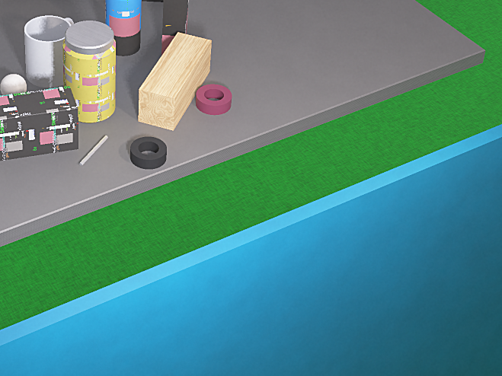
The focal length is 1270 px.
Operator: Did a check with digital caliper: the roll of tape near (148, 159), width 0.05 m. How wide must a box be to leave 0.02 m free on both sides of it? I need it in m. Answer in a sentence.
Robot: That comes to 0.09 m.
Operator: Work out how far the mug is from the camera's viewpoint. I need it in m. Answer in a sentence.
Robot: The mug is at a depth of 1.88 m.
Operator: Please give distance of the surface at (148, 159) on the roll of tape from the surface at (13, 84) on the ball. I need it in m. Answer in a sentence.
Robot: The distance from the surface at (148, 159) on the roll of tape to the surface at (13, 84) on the ball is 0.25 m.
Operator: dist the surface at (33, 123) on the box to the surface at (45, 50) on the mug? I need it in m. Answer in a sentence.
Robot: As the crow flies, the surface at (33, 123) on the box to the surface at (45, 50) on the mug is 0.16 m.
